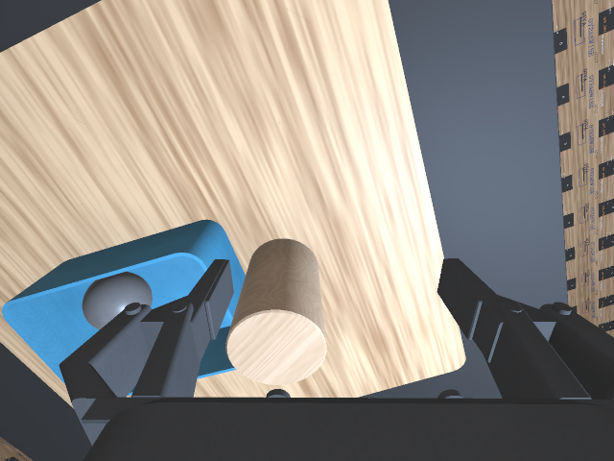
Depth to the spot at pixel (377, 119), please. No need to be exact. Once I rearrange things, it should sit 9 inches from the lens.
~8 inches

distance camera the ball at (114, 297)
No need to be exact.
~8 inches

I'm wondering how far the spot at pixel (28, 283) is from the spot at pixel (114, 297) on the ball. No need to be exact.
~4 inches

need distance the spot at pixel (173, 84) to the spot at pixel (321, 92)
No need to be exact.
~4 inches

